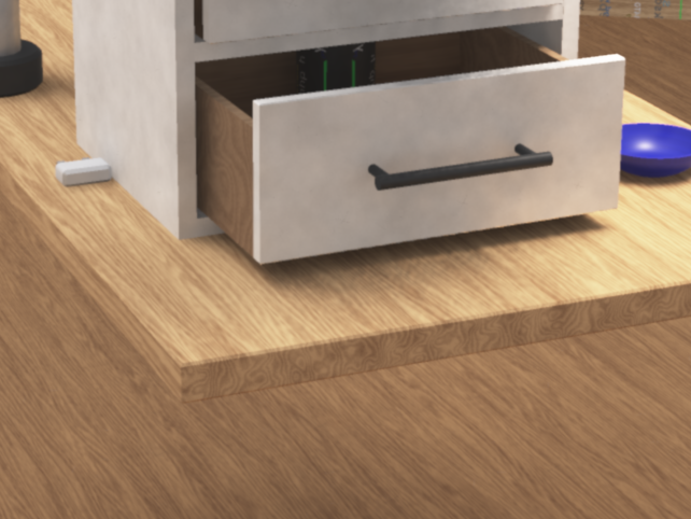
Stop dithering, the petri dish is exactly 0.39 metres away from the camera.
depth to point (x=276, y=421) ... 2.93 metres
